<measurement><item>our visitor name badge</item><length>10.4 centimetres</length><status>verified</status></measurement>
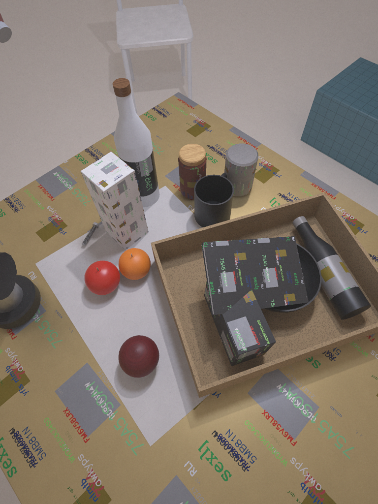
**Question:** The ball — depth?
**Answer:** approximately 56.9 centimetres

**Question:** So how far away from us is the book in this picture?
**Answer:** approximately 60.7 centimetres

